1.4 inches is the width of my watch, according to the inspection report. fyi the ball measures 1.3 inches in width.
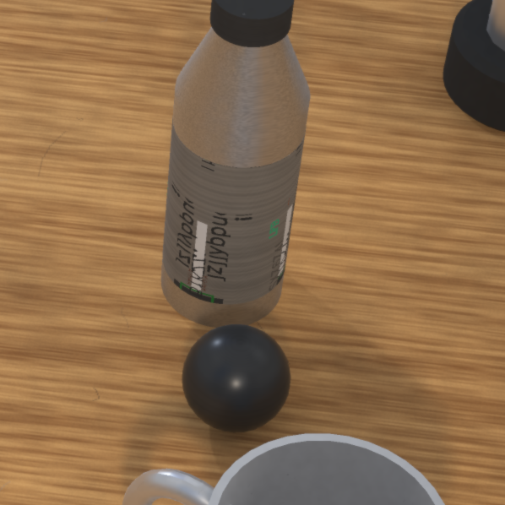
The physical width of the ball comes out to 1.3 inches.
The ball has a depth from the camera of 21.9 inches.
